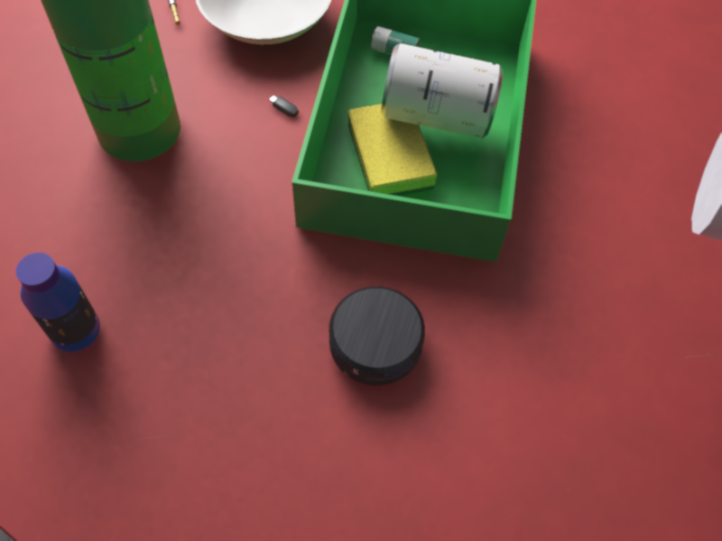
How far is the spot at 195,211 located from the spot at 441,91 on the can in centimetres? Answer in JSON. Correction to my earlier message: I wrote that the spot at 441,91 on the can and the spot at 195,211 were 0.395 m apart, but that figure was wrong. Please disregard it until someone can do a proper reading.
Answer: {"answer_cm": 27}
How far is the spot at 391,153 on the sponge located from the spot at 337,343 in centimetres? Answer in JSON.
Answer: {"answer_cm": 22}
